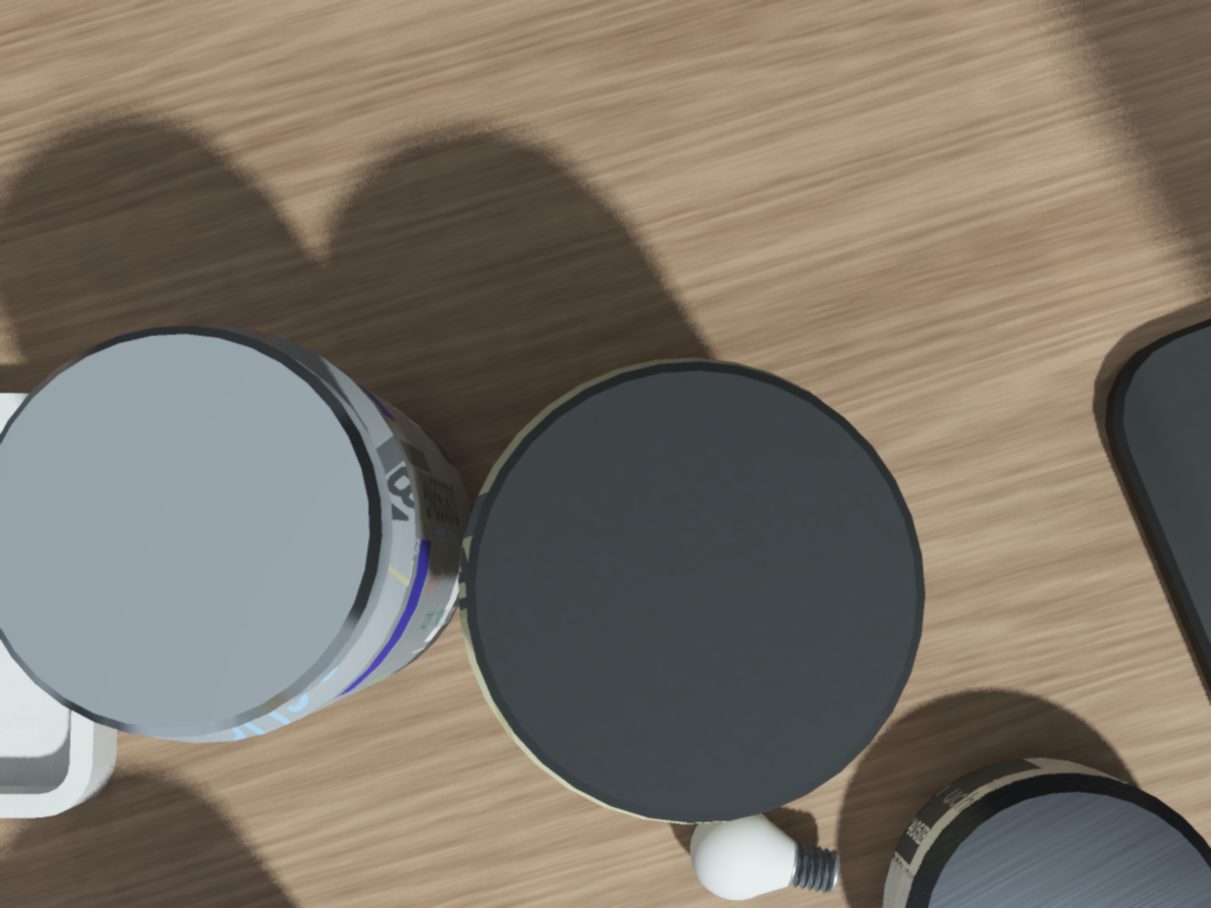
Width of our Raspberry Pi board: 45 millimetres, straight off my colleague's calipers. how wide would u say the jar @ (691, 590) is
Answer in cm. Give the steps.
Depth ≈ 23.4 cm
Opposite edges: (523, 749), (859, 433)
Apparent span = √((859 − 523)² + (749 − 433)²) = 461 px
Focal length ≈ 1320 px
Actual span = depth × apparent span / focal length = 23.4 × 461 / 1320 = 8.2 cm
